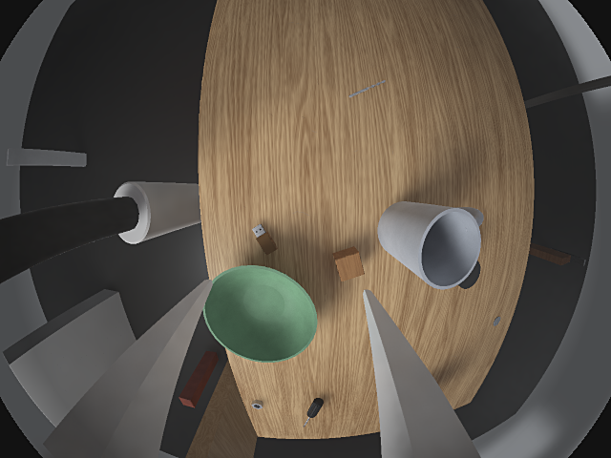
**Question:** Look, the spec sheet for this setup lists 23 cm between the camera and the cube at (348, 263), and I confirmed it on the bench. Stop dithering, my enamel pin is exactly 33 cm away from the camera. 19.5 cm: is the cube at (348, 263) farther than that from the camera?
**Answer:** yes

